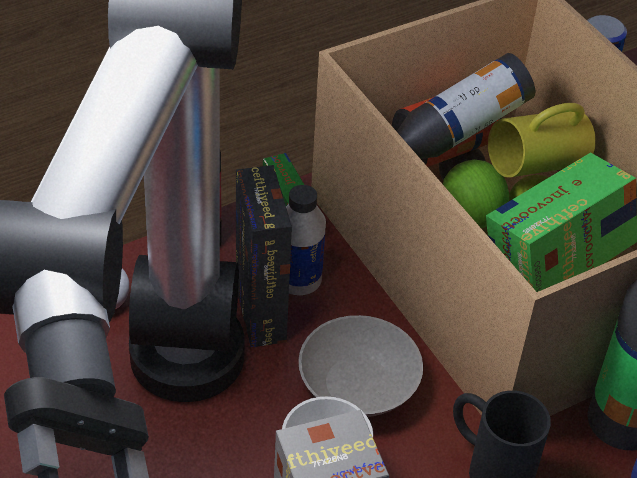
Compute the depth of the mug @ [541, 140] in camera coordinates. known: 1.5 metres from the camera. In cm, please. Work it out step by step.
Distance from the camera = 150.0 cm (given)
There's nothing to calculate: the depth is 150.0 cm.
